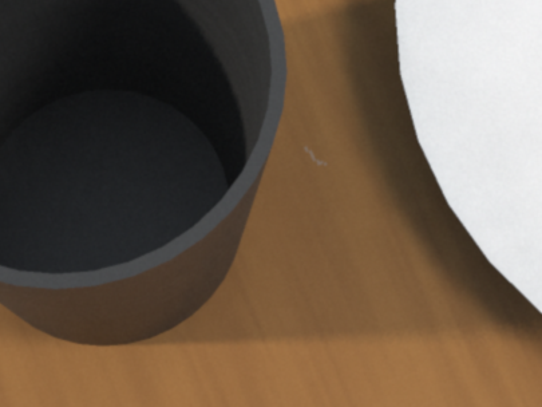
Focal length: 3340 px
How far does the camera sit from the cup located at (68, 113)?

754mm

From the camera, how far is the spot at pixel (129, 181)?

749mm

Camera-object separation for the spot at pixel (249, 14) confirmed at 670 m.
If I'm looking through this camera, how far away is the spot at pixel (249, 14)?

Roughly 670mm. The 670 m figure must have the wrong number or unit.

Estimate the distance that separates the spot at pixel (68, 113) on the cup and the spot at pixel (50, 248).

32mm

